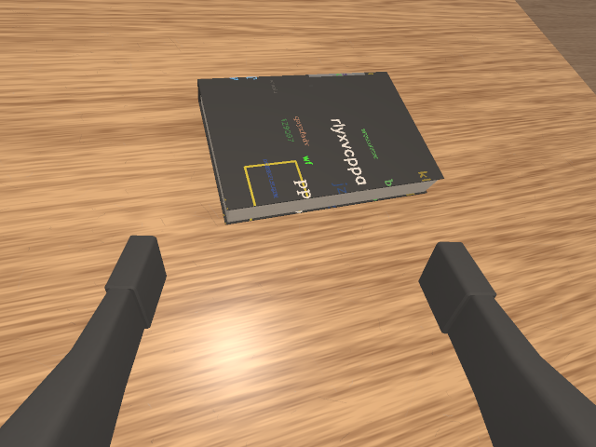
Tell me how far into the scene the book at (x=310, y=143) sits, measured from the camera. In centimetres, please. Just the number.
24.7
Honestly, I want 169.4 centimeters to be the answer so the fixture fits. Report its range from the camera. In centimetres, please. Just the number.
24.7
